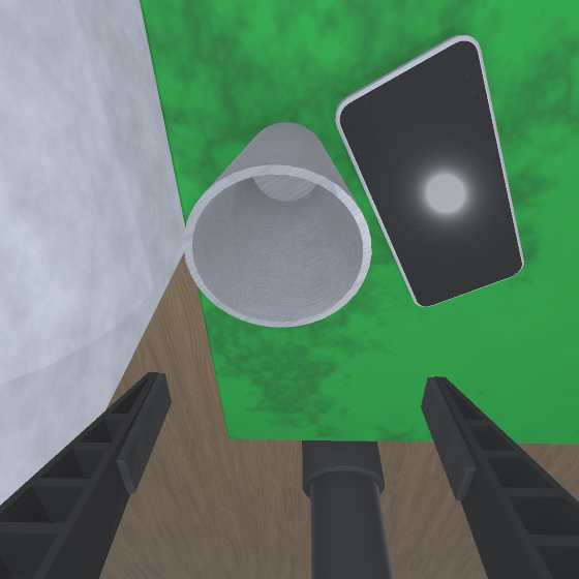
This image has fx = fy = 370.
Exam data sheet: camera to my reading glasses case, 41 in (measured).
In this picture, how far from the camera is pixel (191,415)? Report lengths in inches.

68.9 in.

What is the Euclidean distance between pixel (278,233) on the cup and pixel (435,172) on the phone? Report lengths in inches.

3.8 in.

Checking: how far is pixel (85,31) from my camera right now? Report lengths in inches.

15.5 in.

